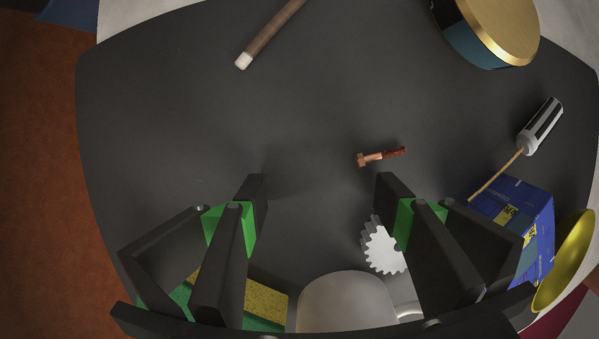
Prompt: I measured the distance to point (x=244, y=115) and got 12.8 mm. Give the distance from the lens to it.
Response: About 12.8 centimetres, going by the photo. Is 12.8 mm a typo?

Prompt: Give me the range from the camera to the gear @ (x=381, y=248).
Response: approximately 12.9 centimetres

